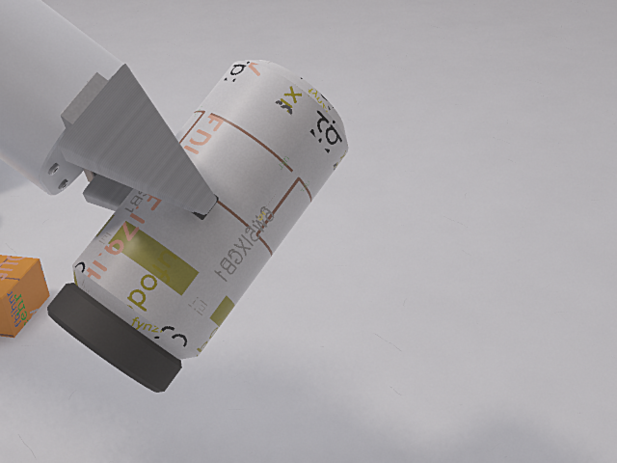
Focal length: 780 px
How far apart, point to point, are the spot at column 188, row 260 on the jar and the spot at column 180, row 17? ~100.4 cm
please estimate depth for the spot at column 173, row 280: ~28 cm
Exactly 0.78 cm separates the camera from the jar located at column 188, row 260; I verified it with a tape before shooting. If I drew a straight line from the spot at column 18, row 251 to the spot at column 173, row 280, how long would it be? ~42.3 cm
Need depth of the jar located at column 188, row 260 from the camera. Roughly 28.2 cm. The 0.78 cm figure must have the wrong number or unit.
